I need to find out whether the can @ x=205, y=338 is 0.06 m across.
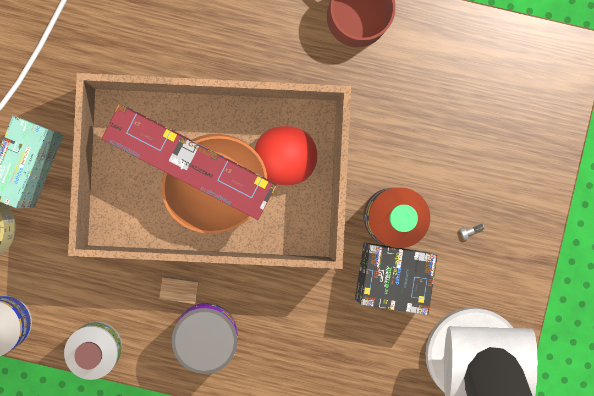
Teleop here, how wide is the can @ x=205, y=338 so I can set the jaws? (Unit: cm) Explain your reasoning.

Distance ≈ 211.1 cm
Edge pixels: (171, 338), (237, 338)
Size in the image = 237 - 171 = 66 px
Focal length ≈ 1880 px
Real size = distance × size in the image / focal length = 211.1 × 66 / 1880 = 7.4 cm
